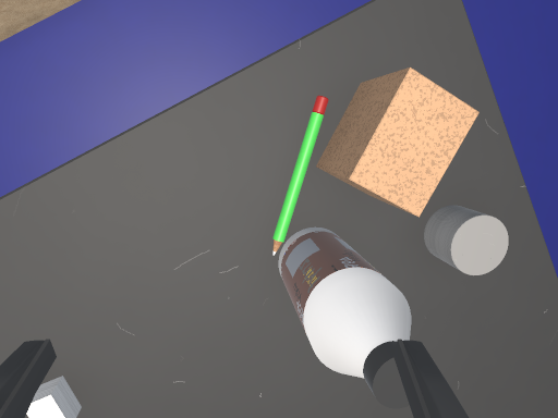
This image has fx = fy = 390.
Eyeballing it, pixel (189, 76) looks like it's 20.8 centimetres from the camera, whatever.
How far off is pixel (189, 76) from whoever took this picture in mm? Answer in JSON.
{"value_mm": 878}
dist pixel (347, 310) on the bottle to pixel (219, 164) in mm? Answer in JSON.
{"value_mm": 173}
